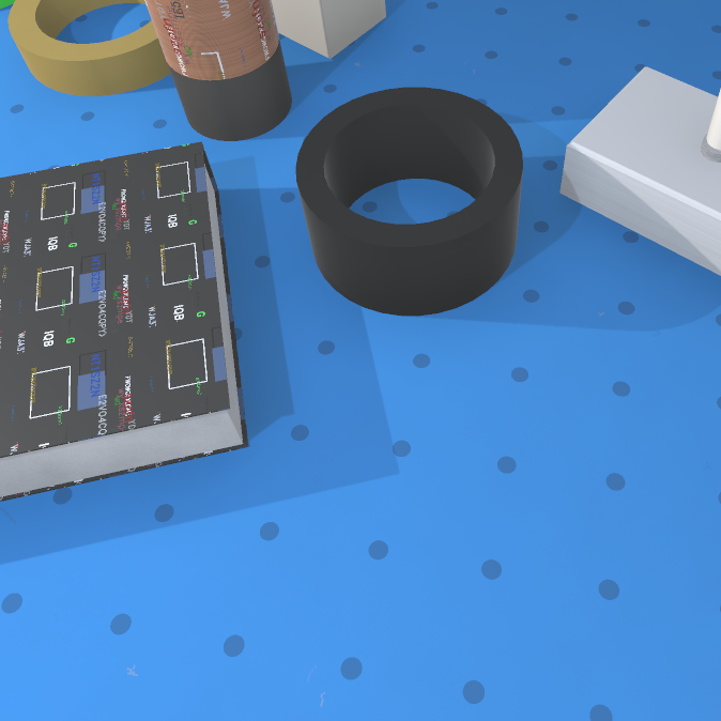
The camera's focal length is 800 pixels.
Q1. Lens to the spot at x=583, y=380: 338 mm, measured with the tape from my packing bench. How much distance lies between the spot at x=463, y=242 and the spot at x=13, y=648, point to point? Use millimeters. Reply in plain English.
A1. It comes to 229 mm.

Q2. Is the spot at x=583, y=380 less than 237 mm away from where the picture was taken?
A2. No.

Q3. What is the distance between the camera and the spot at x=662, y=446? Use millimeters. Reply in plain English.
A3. 317 mm.

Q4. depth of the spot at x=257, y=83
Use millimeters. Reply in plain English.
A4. It's 418 mm away.

